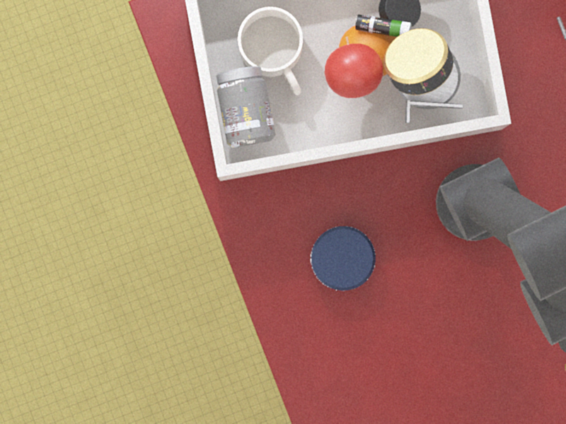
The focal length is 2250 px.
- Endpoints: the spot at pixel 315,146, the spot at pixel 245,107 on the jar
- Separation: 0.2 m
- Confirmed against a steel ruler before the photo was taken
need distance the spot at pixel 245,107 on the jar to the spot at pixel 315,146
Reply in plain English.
According to the information above, 0.2 m.

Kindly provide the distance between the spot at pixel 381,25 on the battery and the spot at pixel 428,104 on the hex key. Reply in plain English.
I get 0.15 m.

